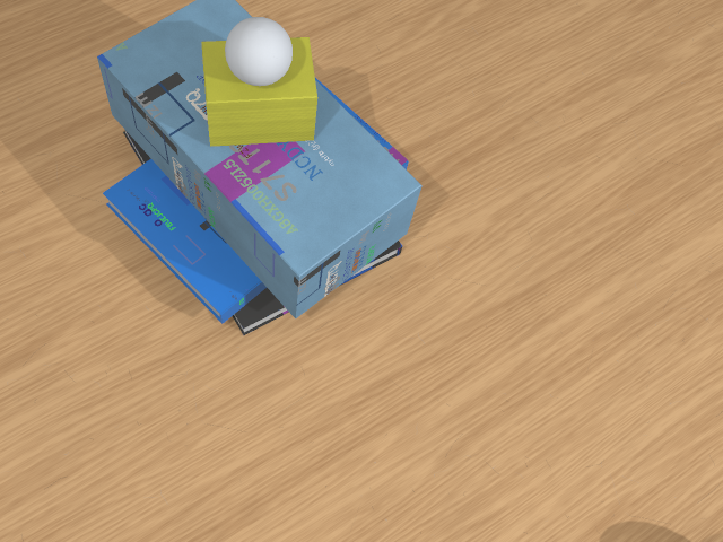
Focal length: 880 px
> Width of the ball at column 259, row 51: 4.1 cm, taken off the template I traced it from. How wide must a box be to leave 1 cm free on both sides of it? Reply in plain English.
Going by the figure you gave, it's 6.1 cm.
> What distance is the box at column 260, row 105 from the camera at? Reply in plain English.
It's 57.4 cm away.
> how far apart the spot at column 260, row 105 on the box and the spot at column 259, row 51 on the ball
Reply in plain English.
Straight line: 4.5 cm.
